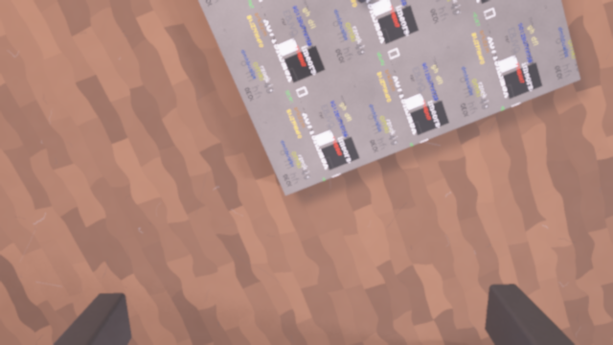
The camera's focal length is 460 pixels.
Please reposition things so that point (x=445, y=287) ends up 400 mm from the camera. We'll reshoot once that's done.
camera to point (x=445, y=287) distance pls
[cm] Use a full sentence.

Point (x=445, y=287) is at a depth of 36 cm.

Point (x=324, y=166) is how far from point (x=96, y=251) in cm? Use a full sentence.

Going straight from point (x=96, y=251) to point (x=324, y=166) covers 18.9 cm.

